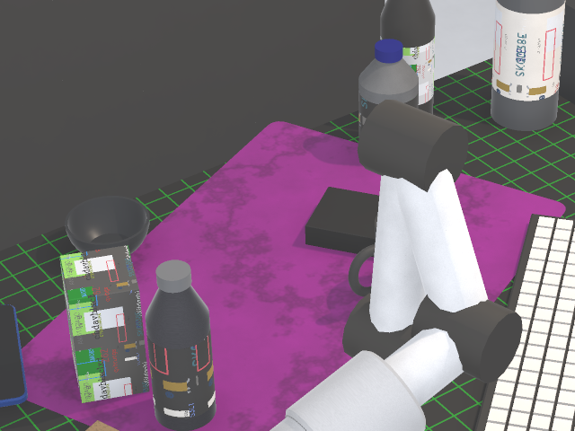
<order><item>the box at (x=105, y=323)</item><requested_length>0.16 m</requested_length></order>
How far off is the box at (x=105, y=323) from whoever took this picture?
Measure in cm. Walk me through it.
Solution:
Physical size ≈ 13.7 cm
Edge pixels: (96, 250), (115, 396)
Size in pixels = √((115 - 96)² + (396 - 250)²) = 147 px
Focal length ≈ 1690 px
Distance = focal length × physical size / size in pixels = 1690 × 13.7 / 147 = 157.5 cm
